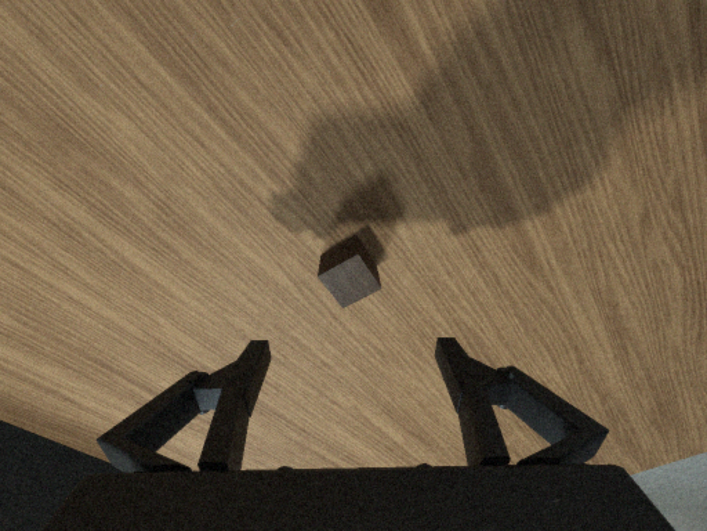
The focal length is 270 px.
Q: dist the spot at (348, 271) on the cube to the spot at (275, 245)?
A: Around 6 cm
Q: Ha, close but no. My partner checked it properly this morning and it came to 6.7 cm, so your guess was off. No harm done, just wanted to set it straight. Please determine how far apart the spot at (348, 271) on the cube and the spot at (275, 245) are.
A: 6.7 cm
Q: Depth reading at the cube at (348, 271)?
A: Around 19.1 cm
